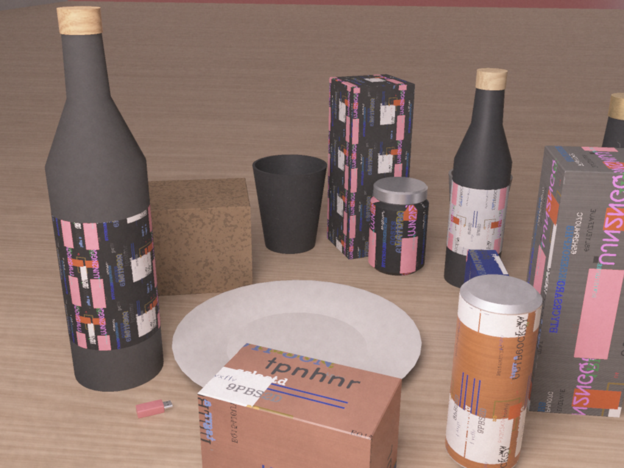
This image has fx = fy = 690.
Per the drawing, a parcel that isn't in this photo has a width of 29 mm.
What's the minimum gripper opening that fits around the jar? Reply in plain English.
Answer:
Edge to edge, the jar spans 63 mm.
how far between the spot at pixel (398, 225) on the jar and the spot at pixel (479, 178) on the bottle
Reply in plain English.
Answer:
A string stretched from the spot at pixel (398, 225) on the jar to the spot at pixel (479, 178) on the bottle would measure 104 mm.
